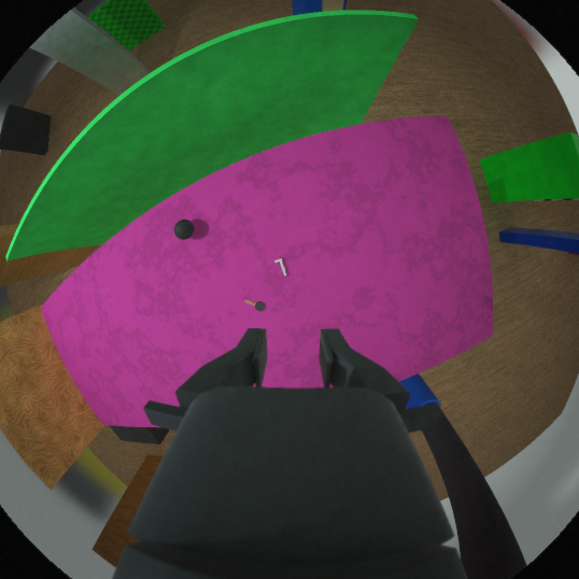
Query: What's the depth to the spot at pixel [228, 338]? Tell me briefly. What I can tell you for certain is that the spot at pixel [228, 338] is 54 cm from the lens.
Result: No need to estimate: it's 54 cm.
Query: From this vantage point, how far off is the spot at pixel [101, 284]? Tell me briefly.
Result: It's 53.3 cm away.
